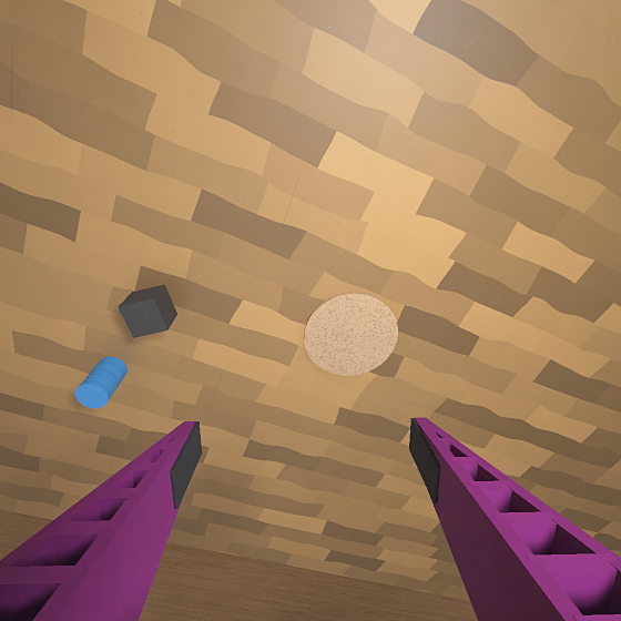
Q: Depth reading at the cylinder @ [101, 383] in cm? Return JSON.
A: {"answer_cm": 33.4}
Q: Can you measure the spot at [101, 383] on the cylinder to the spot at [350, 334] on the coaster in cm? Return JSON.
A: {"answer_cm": 23.9}
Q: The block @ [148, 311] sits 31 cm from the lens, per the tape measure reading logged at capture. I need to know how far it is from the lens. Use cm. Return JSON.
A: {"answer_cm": 31}
